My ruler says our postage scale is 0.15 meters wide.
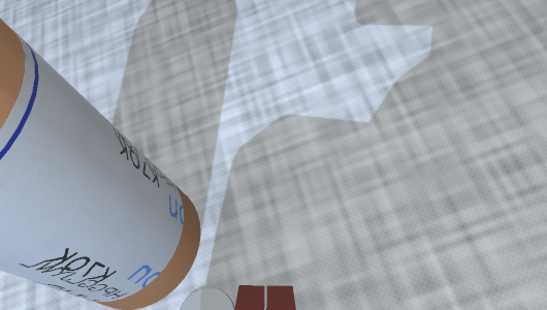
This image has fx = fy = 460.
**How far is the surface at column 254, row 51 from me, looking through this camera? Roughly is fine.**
0.21 meters

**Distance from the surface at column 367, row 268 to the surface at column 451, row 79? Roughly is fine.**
0.08 meters

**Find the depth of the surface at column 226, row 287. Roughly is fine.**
0.16 meters

